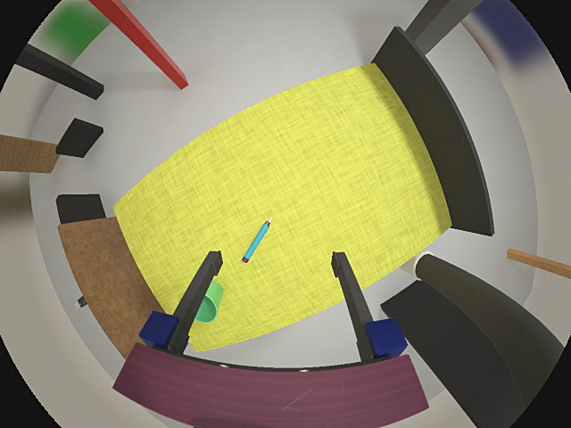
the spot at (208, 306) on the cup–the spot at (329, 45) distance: 202.8 cm
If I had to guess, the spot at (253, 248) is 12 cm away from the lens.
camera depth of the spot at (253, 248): 44.2 cm
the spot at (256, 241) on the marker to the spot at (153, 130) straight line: 161.2 cm
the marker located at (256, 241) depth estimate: 44 cm
